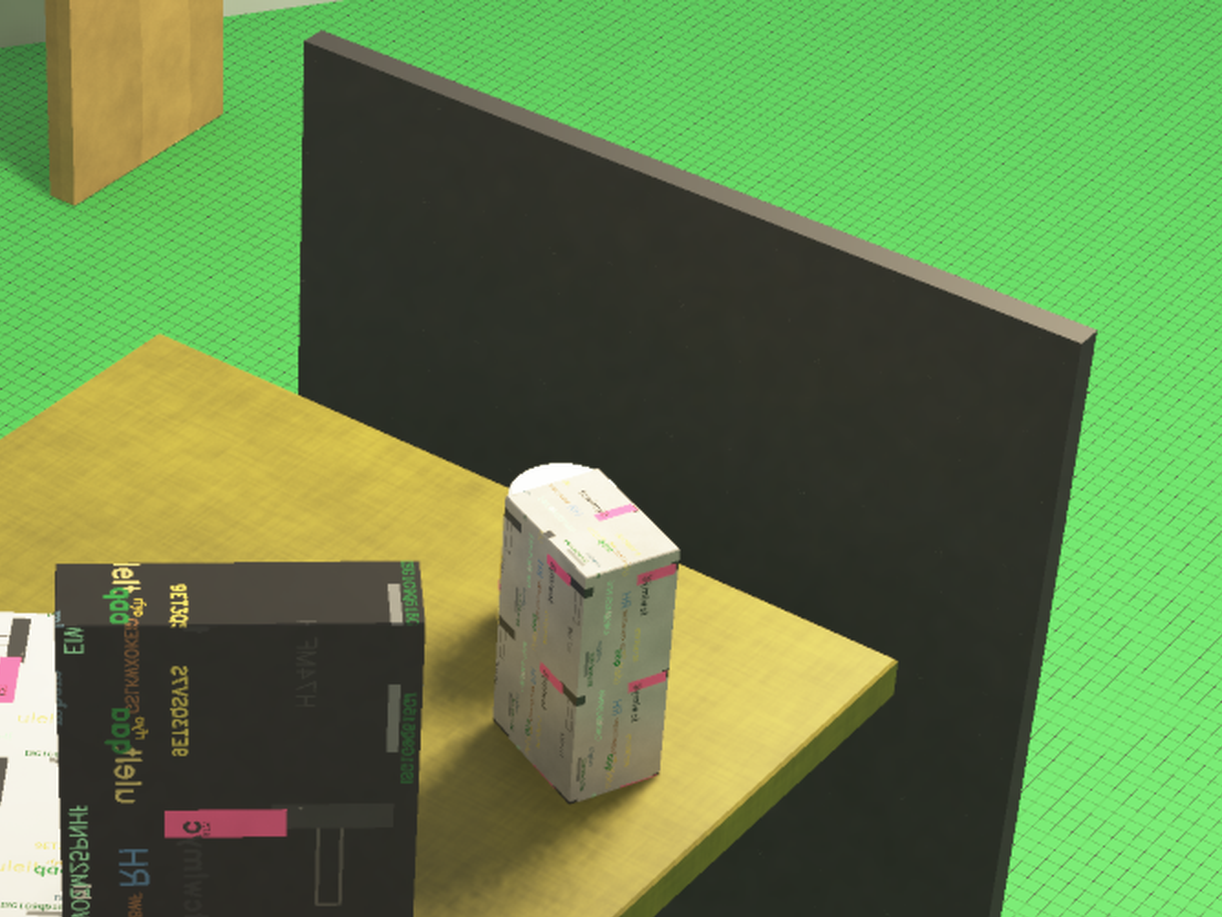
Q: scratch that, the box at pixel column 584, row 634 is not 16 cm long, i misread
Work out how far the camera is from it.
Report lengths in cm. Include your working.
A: True size ≈ 19.4 cm
Edges: (576, 801), (595, 470)
Apparent size = √((595 − 576)² + (801 − 470)²) = 332 px
Focal length ≈ 3970 px
Distance from the camera = focal length × true size / apparent size = 3970 × 19.4 / 332 = 232.0 cm
